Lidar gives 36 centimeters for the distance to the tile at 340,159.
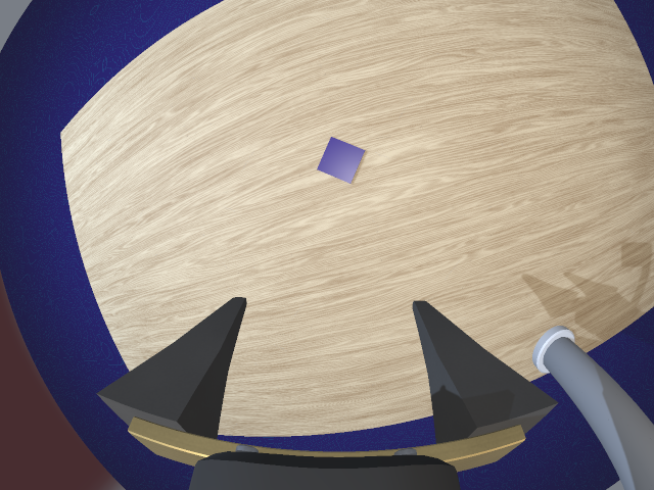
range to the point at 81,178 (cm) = 44
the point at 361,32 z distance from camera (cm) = 32
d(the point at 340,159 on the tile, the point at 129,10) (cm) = 204
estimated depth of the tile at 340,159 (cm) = 36
